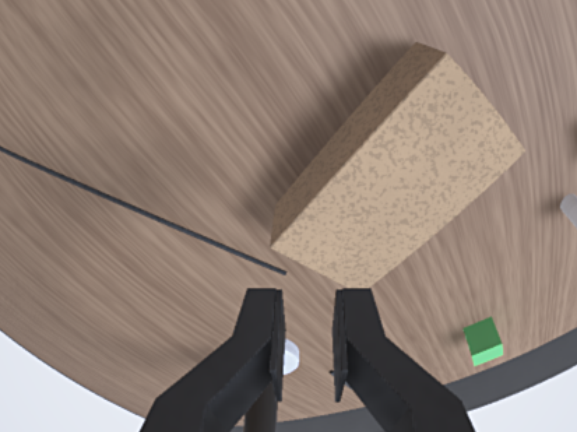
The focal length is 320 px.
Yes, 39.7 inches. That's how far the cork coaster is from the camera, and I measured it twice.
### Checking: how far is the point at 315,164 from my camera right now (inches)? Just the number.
8.8

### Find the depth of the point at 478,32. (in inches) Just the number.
6.4

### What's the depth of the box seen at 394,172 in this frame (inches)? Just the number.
7

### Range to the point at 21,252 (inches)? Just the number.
12.6

